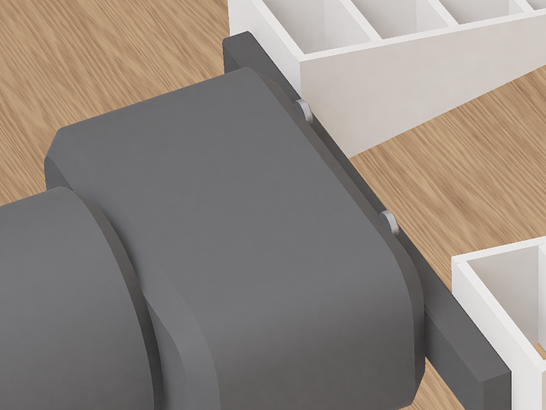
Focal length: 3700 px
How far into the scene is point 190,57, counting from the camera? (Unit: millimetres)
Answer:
Approximately 2165 millimetres
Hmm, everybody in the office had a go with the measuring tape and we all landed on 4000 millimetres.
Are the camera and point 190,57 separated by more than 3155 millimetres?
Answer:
Yes
